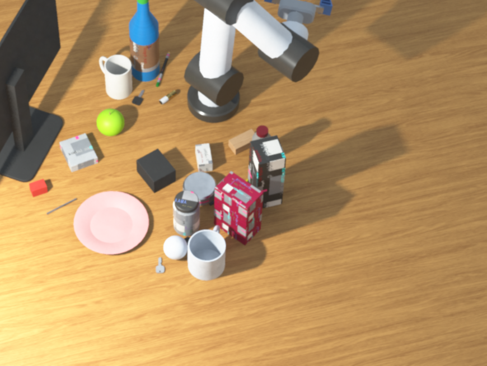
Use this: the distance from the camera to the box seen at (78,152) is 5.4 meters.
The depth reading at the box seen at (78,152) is 5.4 meters.
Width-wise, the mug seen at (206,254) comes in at 0.12 meters.
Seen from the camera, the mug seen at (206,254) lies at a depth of 5.21 meters.
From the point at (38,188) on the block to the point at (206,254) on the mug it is 0.63 meters.
